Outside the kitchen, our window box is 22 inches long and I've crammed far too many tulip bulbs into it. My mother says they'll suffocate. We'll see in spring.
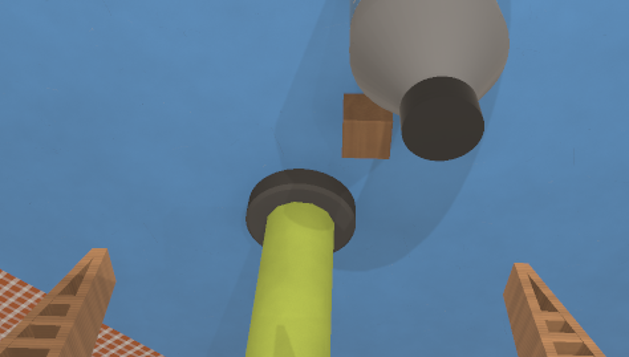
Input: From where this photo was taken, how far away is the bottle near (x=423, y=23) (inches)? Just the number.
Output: 8.7
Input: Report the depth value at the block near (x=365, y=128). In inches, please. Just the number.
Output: 15.3
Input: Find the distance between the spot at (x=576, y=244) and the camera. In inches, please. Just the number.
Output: 20
